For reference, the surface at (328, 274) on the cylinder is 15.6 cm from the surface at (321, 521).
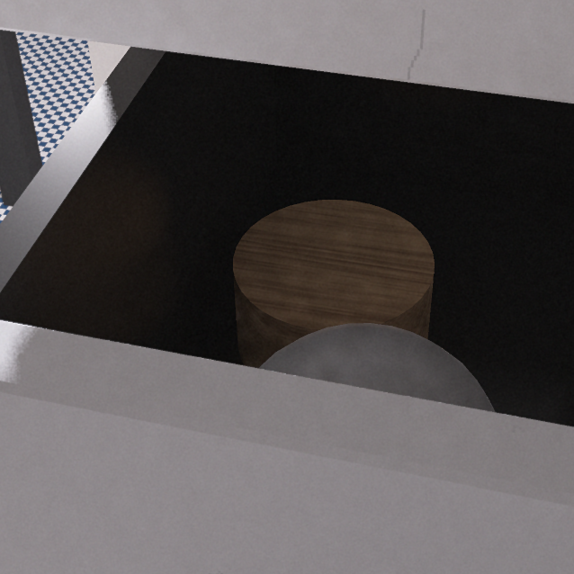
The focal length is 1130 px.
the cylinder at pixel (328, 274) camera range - 31.5 cm
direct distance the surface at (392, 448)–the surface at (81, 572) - 6.8 cm
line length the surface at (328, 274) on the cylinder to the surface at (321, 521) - 15.6 cm
